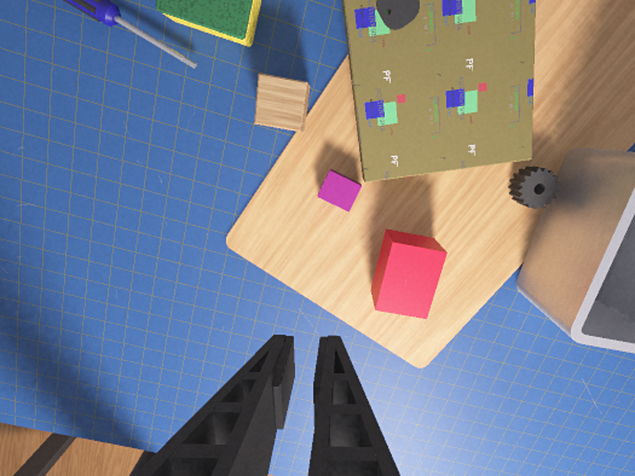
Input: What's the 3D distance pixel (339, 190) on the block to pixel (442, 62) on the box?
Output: 12 cm
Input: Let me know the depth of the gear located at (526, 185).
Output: 29 cm
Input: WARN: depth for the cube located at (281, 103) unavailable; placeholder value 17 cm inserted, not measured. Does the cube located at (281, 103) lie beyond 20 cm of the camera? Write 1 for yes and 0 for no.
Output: 1
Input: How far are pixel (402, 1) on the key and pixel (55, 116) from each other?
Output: 29 cm
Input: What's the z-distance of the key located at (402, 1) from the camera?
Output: 25 cm
